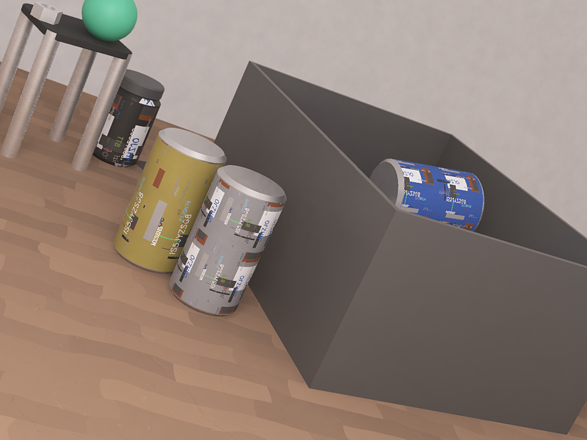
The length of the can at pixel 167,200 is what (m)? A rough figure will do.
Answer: 0.13
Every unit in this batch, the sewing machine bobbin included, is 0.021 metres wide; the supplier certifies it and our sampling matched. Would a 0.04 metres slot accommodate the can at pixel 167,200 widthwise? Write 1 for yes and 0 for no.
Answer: 0
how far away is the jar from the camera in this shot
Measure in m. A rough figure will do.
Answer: 1.07
